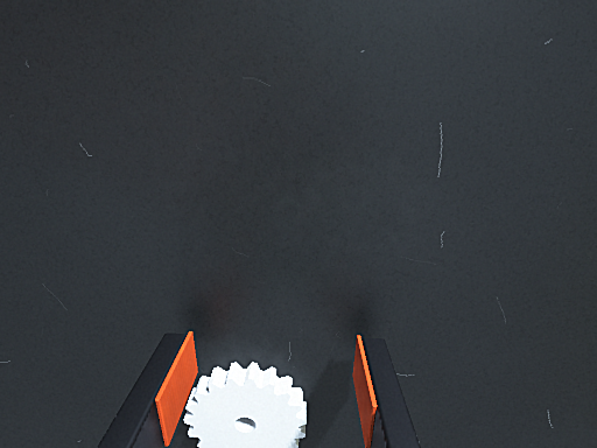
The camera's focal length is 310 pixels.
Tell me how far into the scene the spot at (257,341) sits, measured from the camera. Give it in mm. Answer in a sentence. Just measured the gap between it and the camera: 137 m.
Roughly 137 millimeters. The 137 m figure must have the wrong number or unit.
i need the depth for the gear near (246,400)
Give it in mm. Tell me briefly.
Looks like 137 millimeters.
